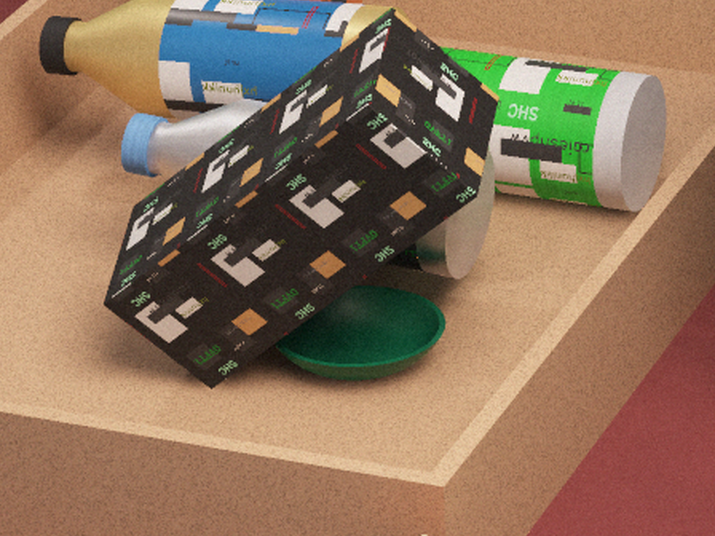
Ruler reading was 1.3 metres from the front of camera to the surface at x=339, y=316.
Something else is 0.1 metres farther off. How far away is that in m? 1.4 metres.
